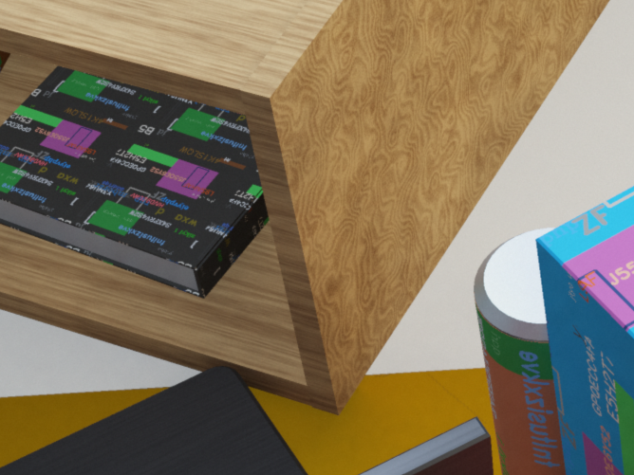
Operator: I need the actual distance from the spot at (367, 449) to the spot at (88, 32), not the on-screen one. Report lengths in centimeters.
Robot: Roughly 19.9 cm
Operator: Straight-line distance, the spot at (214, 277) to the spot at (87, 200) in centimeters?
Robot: Roughly 6.7 cm
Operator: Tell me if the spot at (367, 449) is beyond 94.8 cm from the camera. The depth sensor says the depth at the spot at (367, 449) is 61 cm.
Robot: No
